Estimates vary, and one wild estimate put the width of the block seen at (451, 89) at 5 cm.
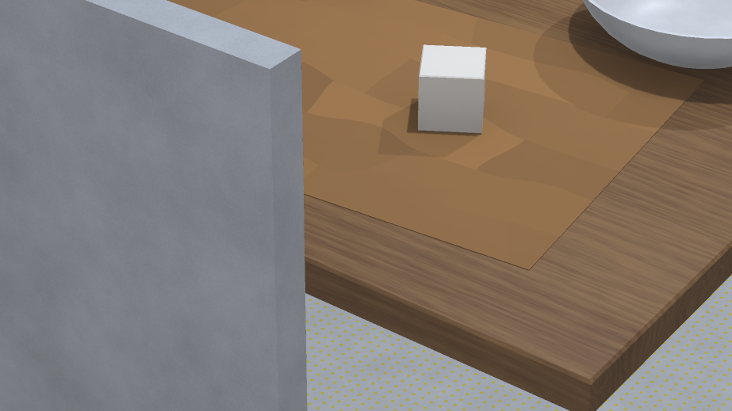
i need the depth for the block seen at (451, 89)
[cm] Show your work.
Physical size ≈ 4.5 cm
Edge pixels: (419, 87), (484, 90)
Size in the image = √((484 - 419)² + (90 - 87)²) = 65 px
Focal length ≈ 1980 px
Distance from the camera = focal length · physical size / size in the image = 1980 · 4.5 / 65 = 137.1 cm
